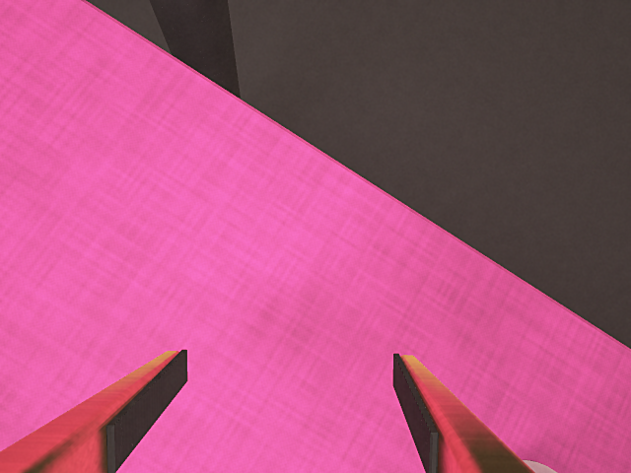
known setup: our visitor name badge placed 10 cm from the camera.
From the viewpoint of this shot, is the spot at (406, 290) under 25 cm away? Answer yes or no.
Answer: Yes
